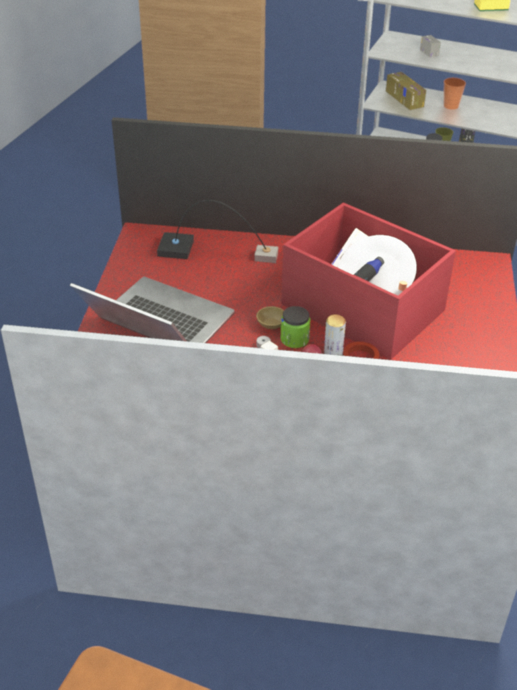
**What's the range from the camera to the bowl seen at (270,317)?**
Depth: 279 cm.

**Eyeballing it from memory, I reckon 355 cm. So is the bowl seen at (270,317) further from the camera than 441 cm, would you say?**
No.

